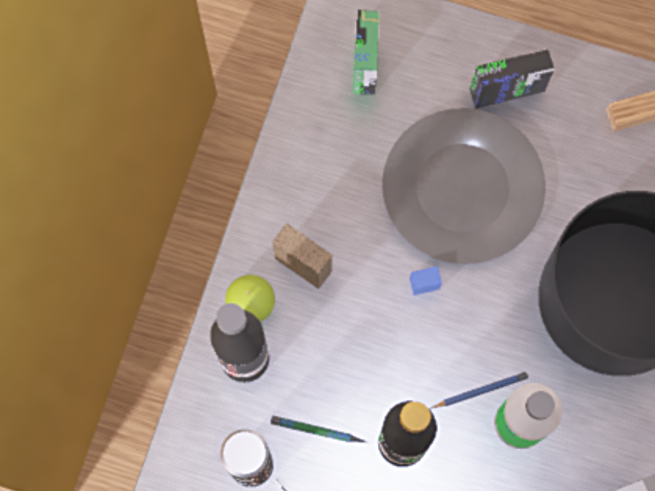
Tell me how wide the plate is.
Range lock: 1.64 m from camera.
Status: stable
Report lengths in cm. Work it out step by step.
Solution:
Distance from the camera ≈ 164.0 cm (given)
Opposite edges: (383, 186), (544, 186)
Size in the image = 544 − 383 = 161 px
Focal length ≈ 1260 px
Actual size = distance from the camera × size in the image / focal length = 164.0 × 161 / 1260 = 21.0 cm
